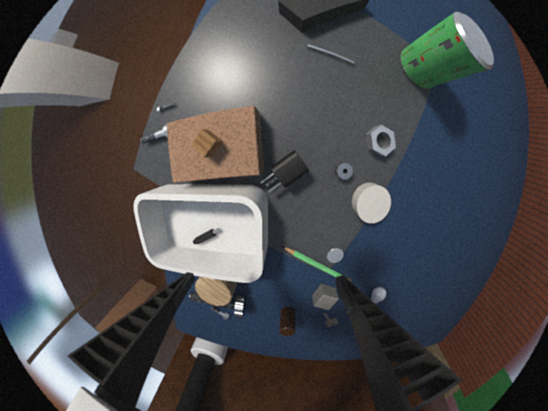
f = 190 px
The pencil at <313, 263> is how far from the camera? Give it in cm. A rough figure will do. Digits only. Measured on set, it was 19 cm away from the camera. 19
